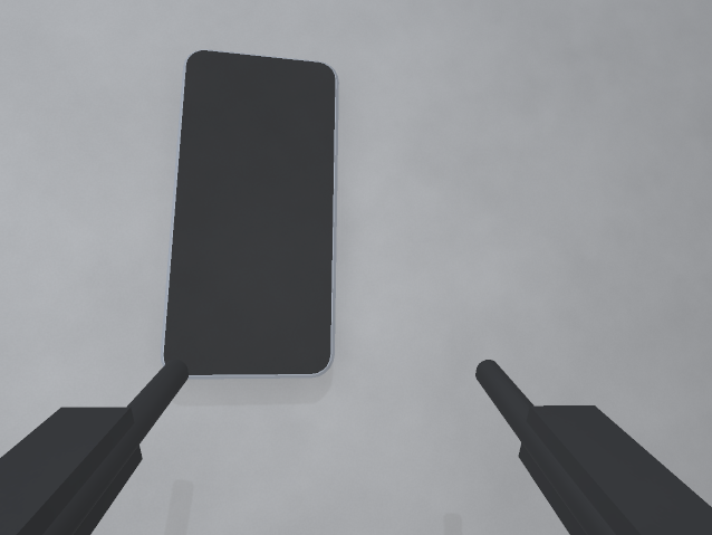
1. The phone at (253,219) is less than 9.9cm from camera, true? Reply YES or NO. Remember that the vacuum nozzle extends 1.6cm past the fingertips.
NO
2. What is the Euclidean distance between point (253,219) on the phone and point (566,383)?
17.6cm
